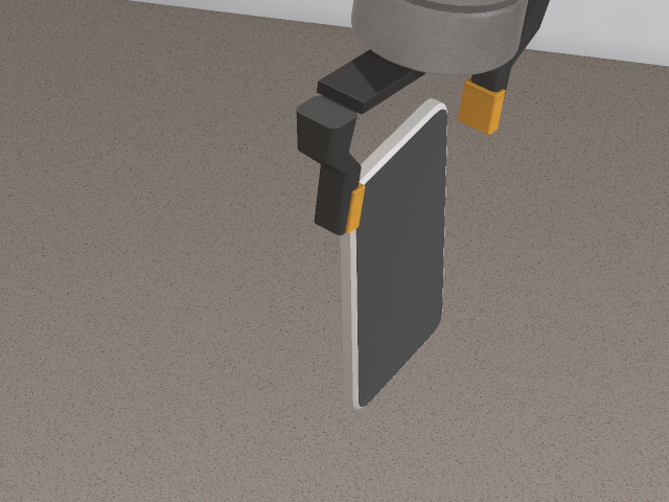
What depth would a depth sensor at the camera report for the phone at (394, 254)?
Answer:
The phone at (394, 254) sits 976 mm from the camera.
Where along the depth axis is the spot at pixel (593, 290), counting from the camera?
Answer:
Relative to the camera, the spot at pixel (593, 290) sits at a depth of 2953 mm.
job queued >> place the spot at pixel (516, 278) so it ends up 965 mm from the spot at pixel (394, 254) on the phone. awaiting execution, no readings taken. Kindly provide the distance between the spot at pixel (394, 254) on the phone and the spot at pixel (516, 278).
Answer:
The straight-line distance between the spot at pixel (394, 254) on the phone and the spot at pixel (516, 278) is 2029 mm.
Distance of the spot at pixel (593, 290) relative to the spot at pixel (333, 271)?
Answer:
Between the spot at pixel (333, 271) and the spot at pixel (593, 290), the distance is 338 mm.
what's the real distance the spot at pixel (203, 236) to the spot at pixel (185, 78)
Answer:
A straight line from the spot at pixel (203, 236) to the spot at pixel (185, 78) would be 733 mm long.
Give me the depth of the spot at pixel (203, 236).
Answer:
The spot at pixel (203, 236) sits 3153 mm from the camera.
